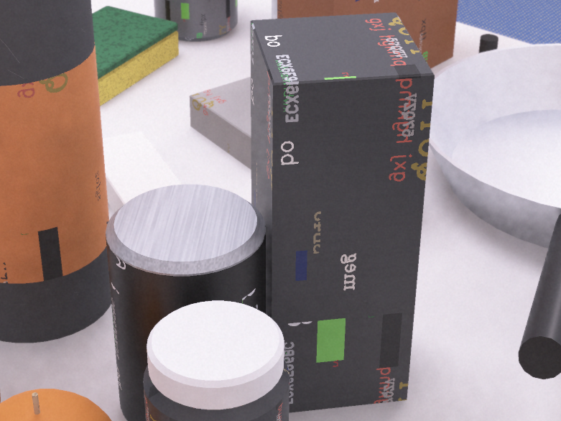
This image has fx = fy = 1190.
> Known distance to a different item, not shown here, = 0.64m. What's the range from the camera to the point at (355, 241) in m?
0.55
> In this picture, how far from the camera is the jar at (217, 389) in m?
0.46
